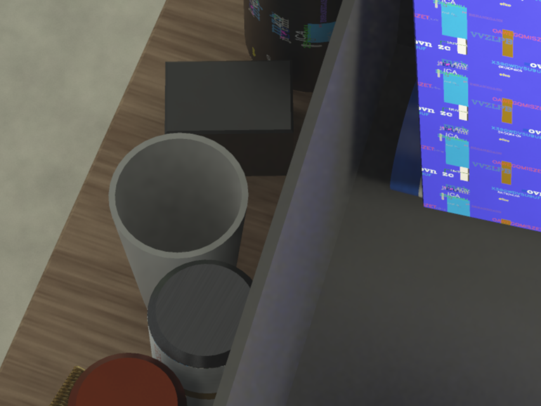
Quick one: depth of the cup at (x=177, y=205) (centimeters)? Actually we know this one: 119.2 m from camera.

About 119.2 centimeters, going by the photo. Is 119.2 m a typo?

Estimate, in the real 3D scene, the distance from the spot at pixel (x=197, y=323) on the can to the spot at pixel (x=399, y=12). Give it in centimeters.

Looks like 26 centimeters.

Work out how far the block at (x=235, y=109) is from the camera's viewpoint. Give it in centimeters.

Maybe 121.3 centimeters.

